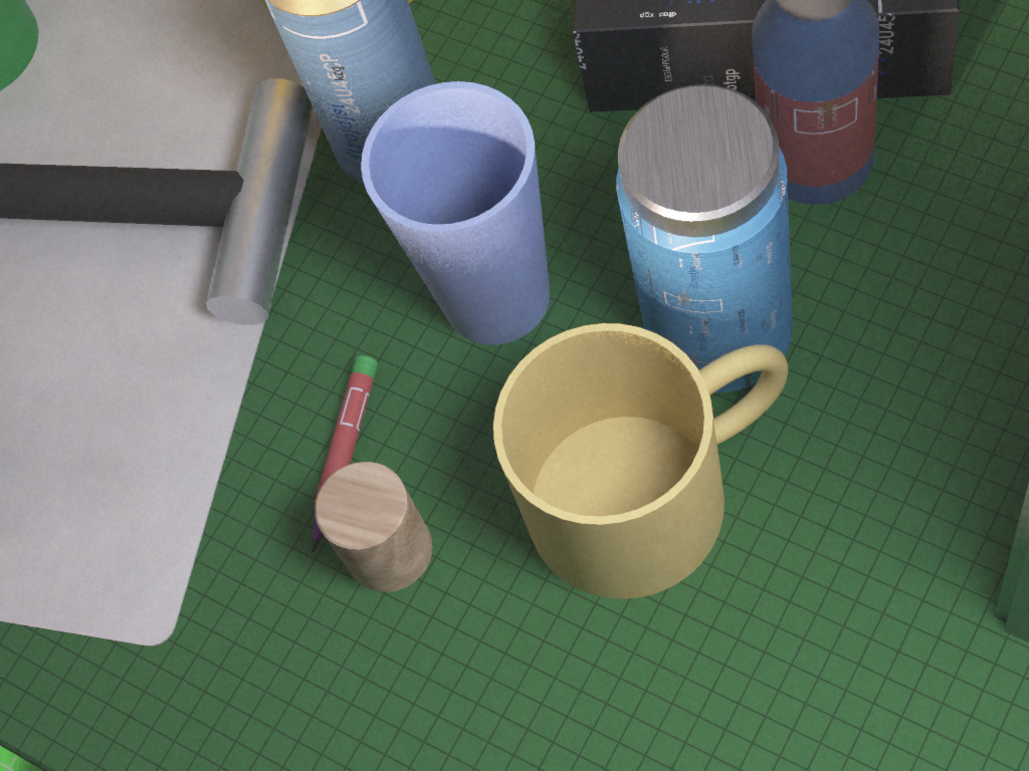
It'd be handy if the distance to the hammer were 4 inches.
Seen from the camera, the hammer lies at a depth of 31.1 inches.
